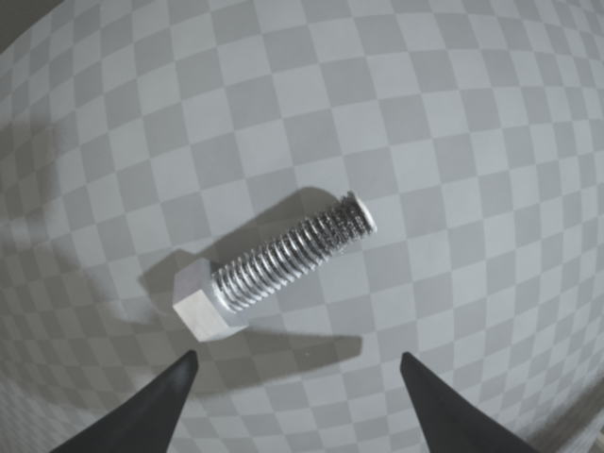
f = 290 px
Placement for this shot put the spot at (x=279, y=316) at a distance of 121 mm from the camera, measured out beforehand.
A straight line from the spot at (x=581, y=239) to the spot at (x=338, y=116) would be 156 mm long.
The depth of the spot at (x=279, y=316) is 121 mm.
